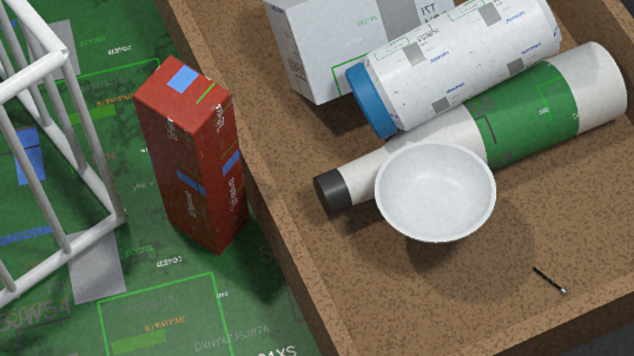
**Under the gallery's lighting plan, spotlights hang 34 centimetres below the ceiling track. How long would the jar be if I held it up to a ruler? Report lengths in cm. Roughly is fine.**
14 centimetres

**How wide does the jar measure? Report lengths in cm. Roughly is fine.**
6 centimetres

